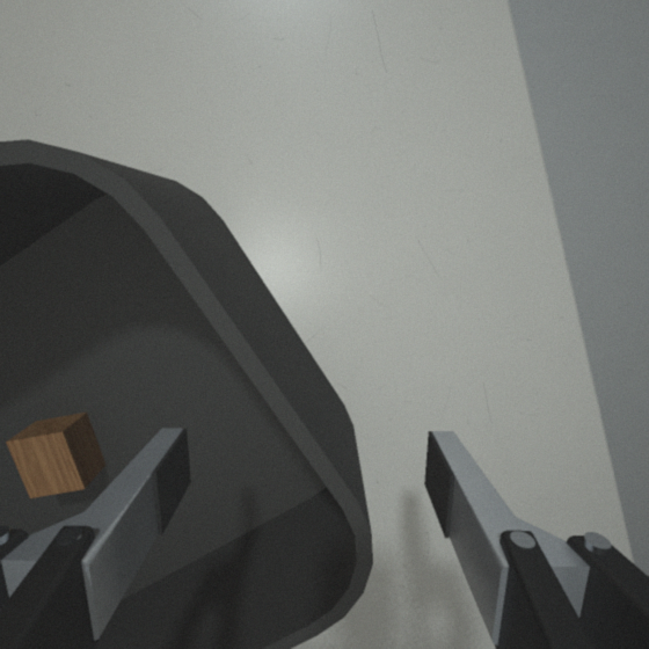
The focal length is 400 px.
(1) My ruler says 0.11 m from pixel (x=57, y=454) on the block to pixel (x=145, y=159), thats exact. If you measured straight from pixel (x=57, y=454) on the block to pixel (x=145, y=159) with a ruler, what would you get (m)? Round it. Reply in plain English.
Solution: From what you told me, 0.11 m.
